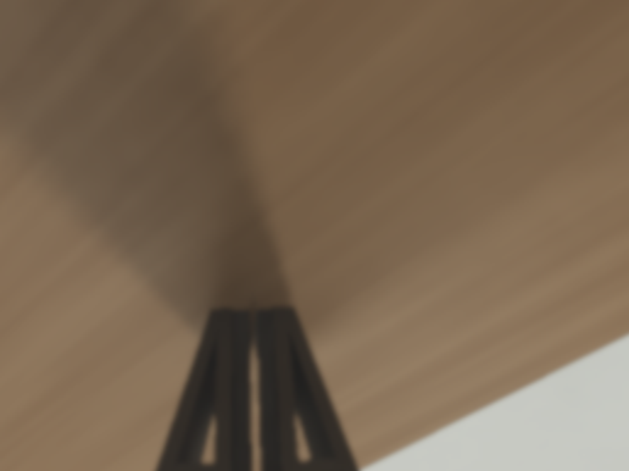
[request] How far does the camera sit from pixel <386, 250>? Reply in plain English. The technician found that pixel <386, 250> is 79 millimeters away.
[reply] It's 79 millimeters.
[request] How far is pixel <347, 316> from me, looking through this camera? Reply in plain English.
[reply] The camera is 86 millimeters from pixel <347, 316>.
